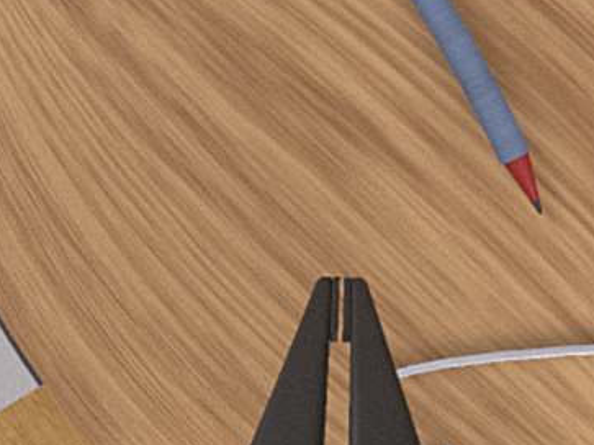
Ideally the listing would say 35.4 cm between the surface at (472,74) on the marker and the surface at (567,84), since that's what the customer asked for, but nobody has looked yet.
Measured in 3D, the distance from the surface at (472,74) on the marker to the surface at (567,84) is 4.9 cm.
